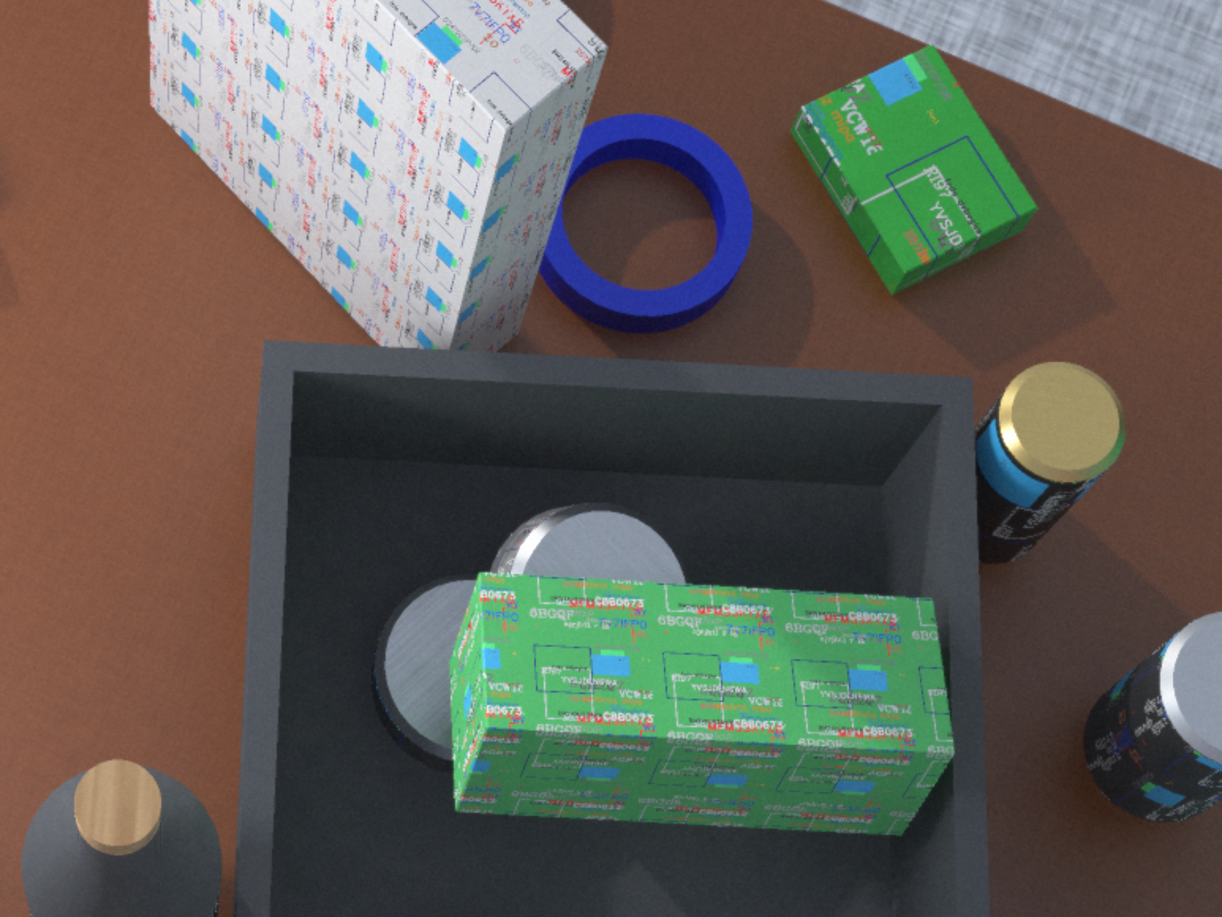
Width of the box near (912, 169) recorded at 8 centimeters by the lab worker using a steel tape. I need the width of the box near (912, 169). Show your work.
True size = 8.0 cm (as stated)
Answer: 8.0 cm
